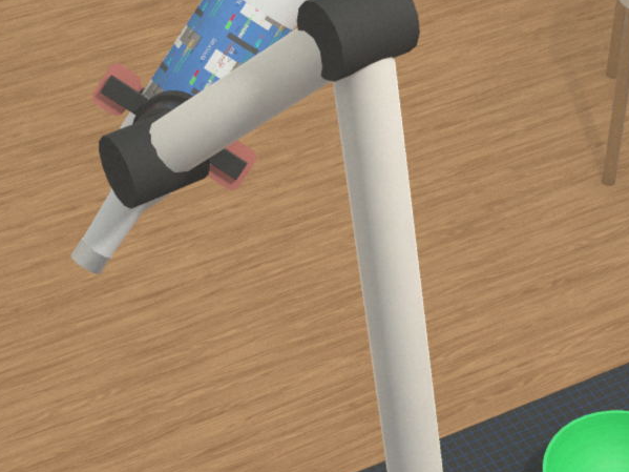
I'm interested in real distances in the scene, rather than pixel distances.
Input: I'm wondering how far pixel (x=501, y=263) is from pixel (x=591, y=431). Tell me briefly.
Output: Roughly 1.553 m.
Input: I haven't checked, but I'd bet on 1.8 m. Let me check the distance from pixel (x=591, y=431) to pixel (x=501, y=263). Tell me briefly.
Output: Around 1.553 m.
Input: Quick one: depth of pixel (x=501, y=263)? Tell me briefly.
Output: 2.994 m from the camera.
